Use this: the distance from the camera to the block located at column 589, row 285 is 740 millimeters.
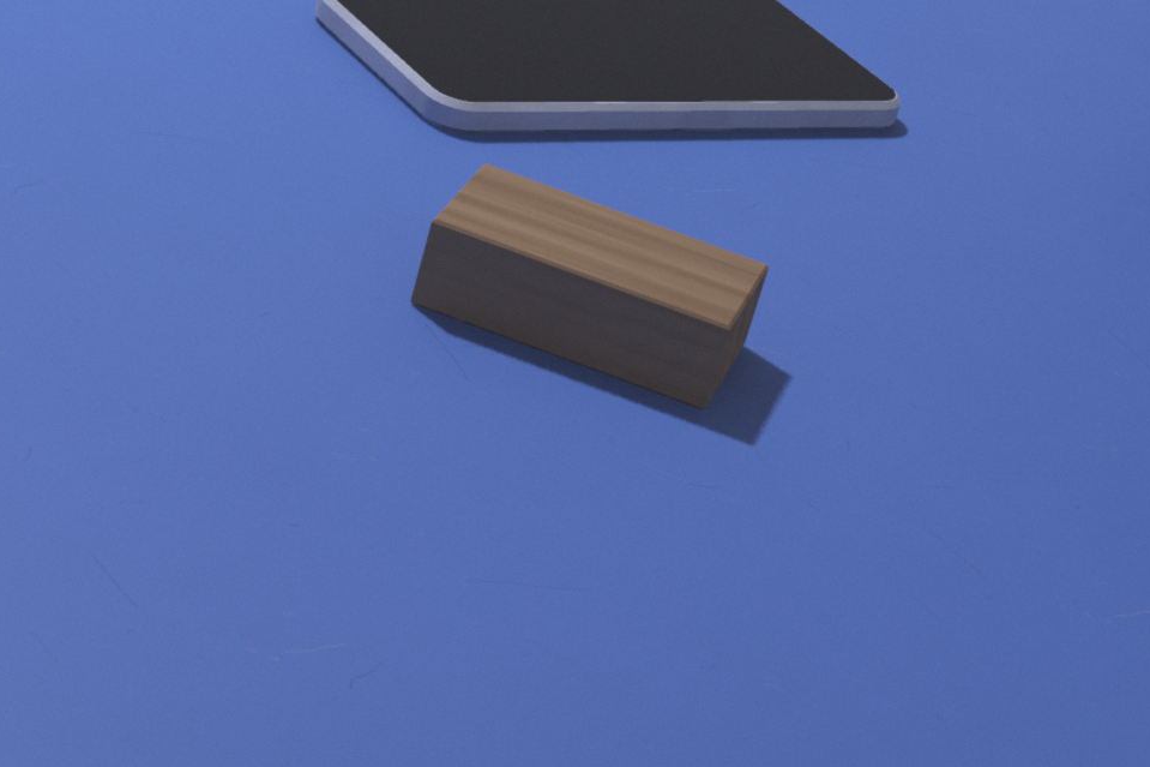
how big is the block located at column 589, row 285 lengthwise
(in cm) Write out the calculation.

Depth ≈ 74.0 cm (given)
Edge pixels: (430, 227), (745, 341)
Span in pixels = √((745 - 430)² + (341 - 227)²) = 335 px
Focal length ≈ 3440 px
True span = depth × span in pixels / focal length = 74.0 × 335 / 3440 = 7.2 cm
